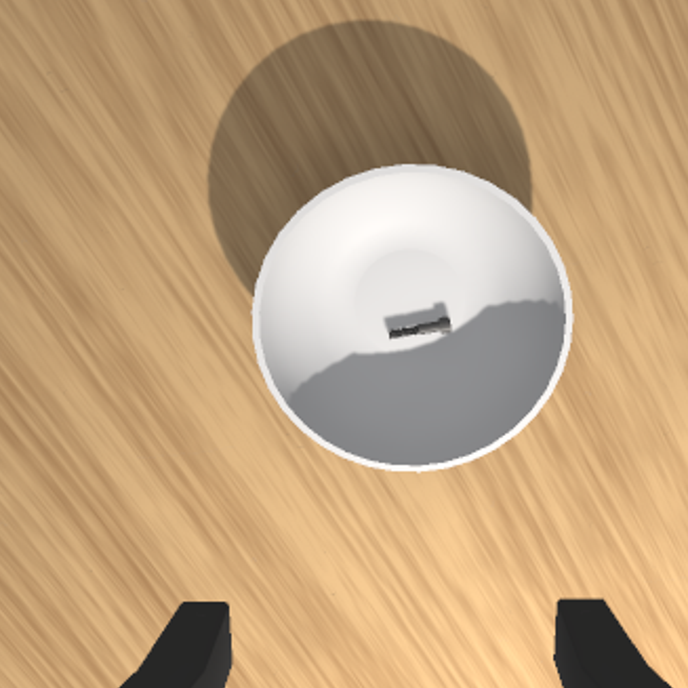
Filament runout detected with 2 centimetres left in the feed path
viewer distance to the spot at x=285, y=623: 38.4 centimetres
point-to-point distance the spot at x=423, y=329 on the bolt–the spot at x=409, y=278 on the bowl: 2.4 centimetres
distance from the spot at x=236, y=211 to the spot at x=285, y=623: 22.3 centimetres
